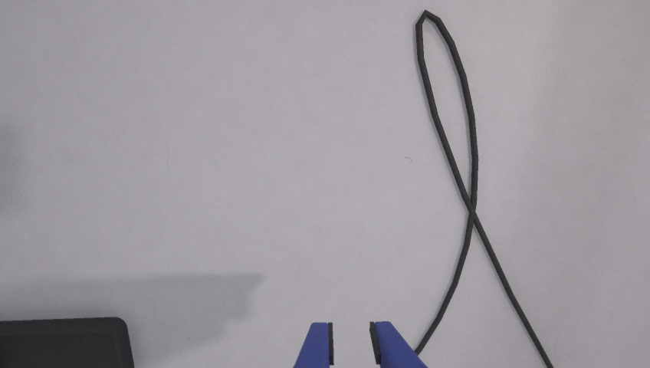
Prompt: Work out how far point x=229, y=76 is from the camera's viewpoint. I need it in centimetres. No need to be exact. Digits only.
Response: 22

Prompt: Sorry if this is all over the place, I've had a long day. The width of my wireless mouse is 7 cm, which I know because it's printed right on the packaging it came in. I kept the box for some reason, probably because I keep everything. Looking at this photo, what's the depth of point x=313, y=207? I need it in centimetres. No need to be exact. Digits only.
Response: 24

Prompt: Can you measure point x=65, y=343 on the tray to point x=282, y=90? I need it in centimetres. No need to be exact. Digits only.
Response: 21

